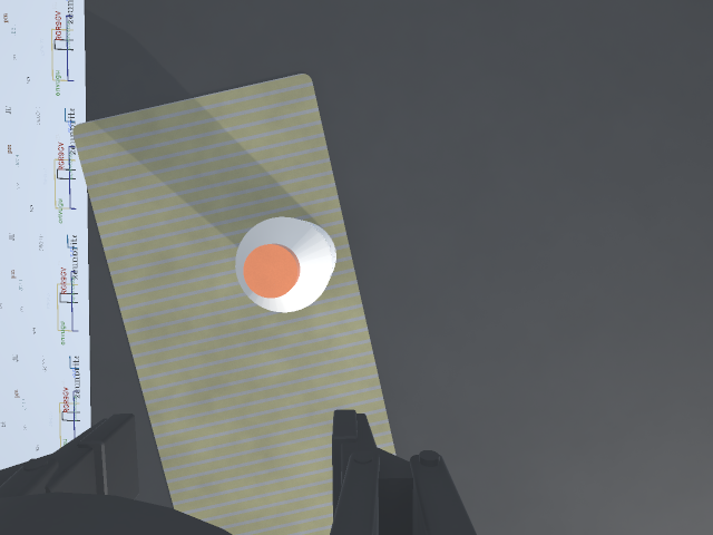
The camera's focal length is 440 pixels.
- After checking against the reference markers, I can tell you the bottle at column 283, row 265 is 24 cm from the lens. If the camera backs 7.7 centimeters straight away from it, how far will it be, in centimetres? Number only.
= 31.7
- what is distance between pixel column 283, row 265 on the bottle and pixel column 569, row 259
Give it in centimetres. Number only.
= 28.3
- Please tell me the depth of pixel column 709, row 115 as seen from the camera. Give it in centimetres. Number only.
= 38.9
